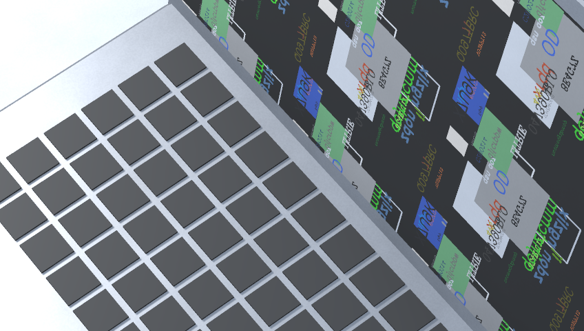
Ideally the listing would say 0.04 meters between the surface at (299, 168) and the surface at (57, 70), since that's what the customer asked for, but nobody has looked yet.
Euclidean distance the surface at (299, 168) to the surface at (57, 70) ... 0.121 meters
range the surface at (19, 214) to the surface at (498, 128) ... 0.217 meters
